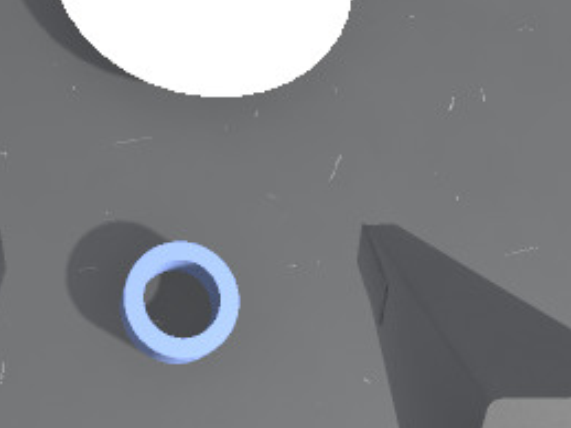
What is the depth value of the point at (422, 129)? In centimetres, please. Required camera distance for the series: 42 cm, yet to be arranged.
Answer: 39
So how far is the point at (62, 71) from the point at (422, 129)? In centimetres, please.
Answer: 18
